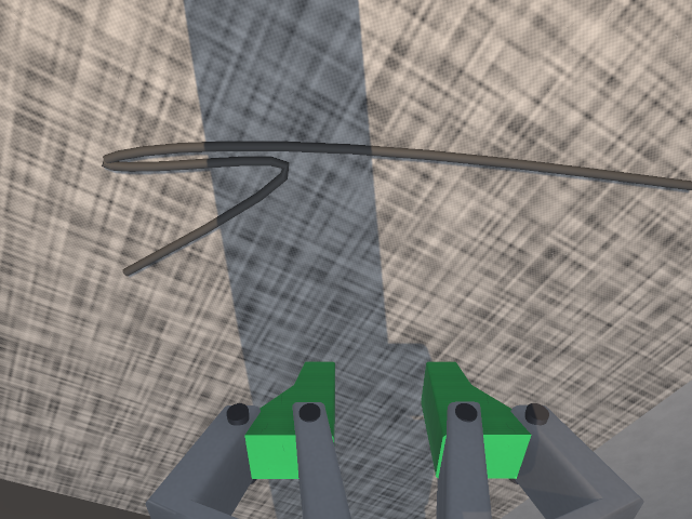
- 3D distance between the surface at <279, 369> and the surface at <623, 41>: 11.1 inches
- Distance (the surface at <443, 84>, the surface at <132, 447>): 14.4 inches
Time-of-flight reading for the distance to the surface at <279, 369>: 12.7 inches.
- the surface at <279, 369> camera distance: 12.7 inches
